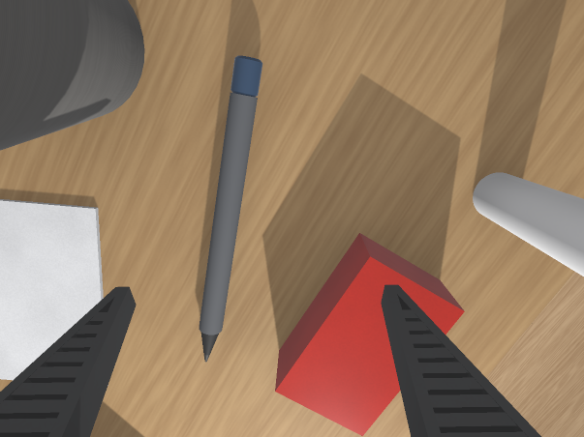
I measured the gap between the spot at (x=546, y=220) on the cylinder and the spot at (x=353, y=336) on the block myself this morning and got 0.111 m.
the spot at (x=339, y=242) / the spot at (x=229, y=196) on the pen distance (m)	0.074
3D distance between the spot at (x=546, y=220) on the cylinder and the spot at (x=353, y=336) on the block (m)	0.111
